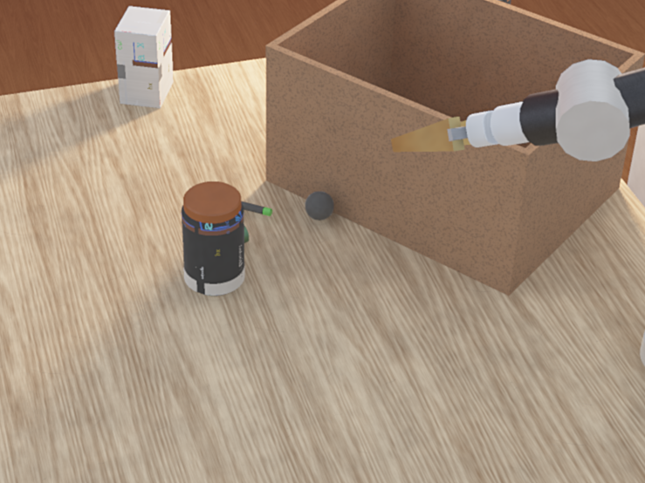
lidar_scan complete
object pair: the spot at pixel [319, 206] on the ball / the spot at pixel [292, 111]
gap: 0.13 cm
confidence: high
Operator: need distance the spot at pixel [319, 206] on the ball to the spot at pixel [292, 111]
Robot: About 0.13 m, going by the photo. Is 0.13 cm a typo?
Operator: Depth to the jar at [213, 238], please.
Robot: About 1.74 m.
